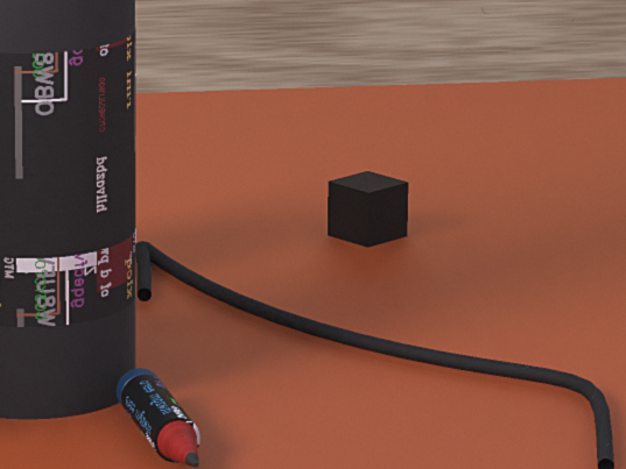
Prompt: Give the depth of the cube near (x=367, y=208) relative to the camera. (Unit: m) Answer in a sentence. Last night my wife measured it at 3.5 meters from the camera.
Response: The depth is 3.5 meters.

